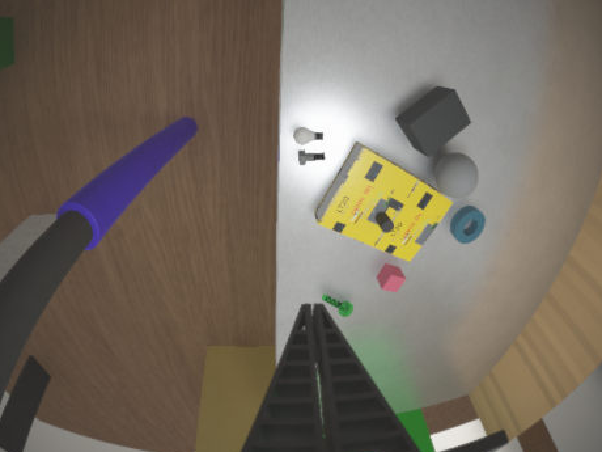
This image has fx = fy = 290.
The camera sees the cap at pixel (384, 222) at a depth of 14.6 inches.
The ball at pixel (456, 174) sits 13.6 inches from the camera.
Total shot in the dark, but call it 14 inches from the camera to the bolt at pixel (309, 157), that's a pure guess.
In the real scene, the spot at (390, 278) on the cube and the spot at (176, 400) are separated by 97.2 inches, point to point.
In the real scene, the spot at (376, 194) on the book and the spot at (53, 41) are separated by 53.7 inches, point to point.
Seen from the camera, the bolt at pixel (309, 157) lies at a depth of 14.2 inches.
